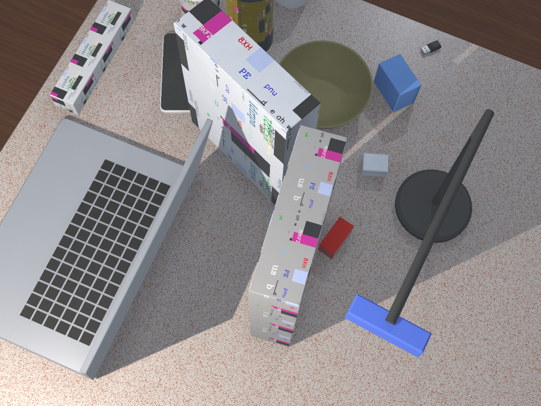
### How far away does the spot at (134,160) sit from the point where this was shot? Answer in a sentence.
The spot at (134,160) sits about 1.12 metres away.

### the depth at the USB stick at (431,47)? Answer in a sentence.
That's 1.201 metres.

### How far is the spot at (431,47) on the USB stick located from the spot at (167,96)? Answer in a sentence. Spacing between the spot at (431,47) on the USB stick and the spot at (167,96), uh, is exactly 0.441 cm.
It looks closer to 0.441 metres, so I'd double-check that 0.441 cm.

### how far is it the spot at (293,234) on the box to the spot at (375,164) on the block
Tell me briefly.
Just about 0.355 metres.

